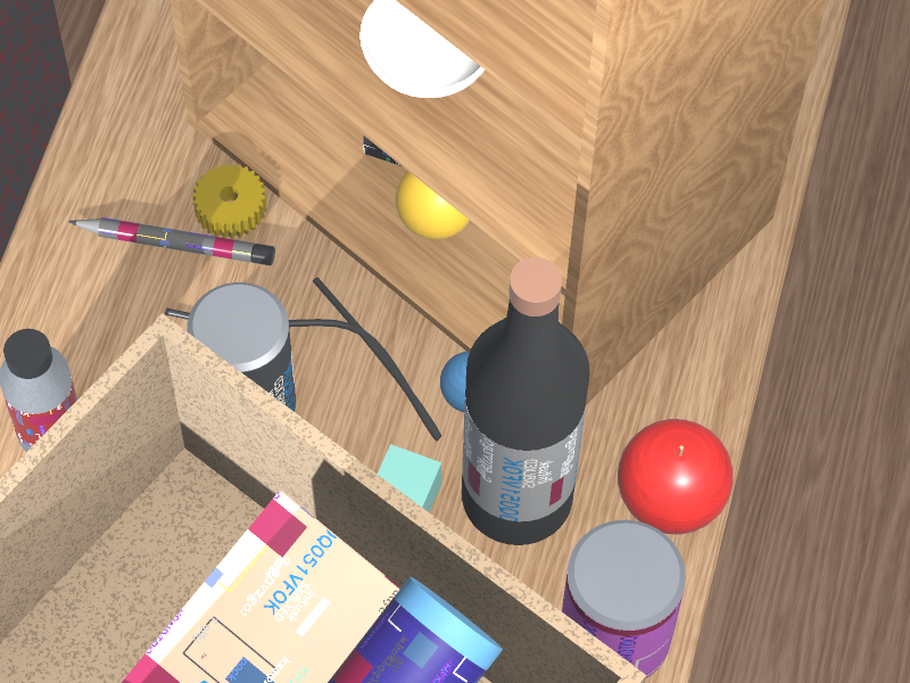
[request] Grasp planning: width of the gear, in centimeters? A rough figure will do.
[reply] 5 cm
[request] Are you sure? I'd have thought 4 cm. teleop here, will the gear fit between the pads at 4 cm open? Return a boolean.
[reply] false
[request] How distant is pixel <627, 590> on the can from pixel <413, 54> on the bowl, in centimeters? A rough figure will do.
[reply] 38 cm
